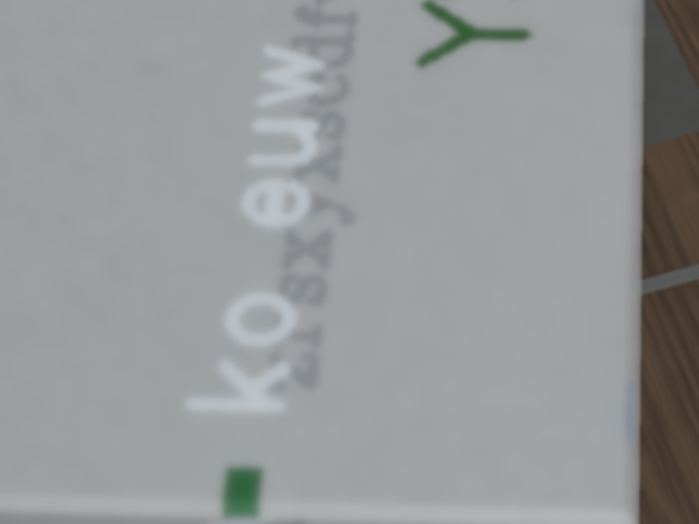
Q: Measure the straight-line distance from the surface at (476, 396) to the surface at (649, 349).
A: approx. 24.1 cm
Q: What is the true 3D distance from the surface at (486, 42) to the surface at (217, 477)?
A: approx. 4 cm
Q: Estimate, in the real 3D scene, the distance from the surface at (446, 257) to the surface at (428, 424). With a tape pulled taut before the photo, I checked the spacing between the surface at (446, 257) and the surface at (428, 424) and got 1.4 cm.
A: 1.4 cm
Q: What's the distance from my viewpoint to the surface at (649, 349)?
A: approx. 39.9 cm
